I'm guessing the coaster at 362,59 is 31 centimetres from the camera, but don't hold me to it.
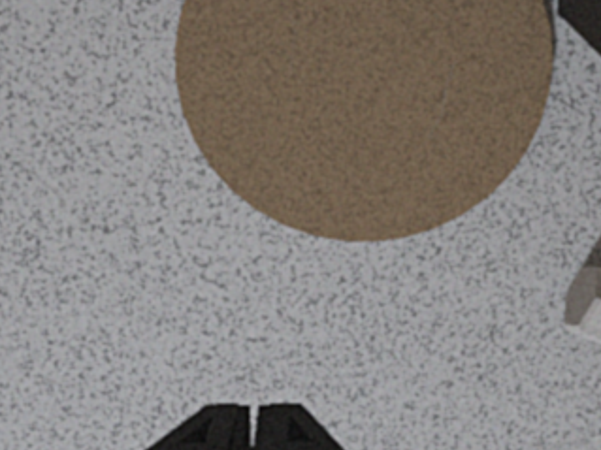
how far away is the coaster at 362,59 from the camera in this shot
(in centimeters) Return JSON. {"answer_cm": 23.7}
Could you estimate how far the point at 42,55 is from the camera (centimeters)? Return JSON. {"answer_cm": 24.5}
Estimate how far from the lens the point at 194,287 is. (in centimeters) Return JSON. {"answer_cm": 27.1}
